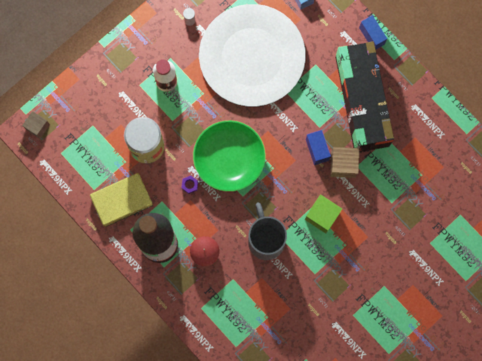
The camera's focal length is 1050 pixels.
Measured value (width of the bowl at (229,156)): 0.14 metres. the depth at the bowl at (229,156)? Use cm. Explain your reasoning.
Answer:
Real size = 14.0 cm (from the question)
Edge pixels: (193, 155), (264, 155)
Size in the image = 264 - 193 = 71 px
Depth = focal length * real size / size in the image = 1050 * 14.0 / 71 = 207.0 cm
